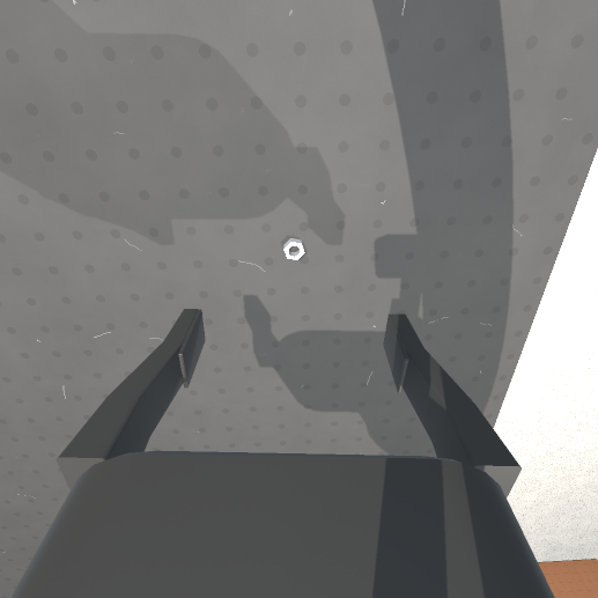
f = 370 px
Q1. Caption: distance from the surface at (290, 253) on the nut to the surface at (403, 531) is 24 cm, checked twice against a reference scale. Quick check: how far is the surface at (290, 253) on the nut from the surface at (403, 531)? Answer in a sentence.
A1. As the crow flies, the surface at (290, 253) on the nut to the surface at (403, 531) is 24 cm.

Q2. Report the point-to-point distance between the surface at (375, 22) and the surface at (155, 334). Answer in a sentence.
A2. A string stretched from the surface at (375, 22) to the surface at (155, 334) would measure 31.4 cm.

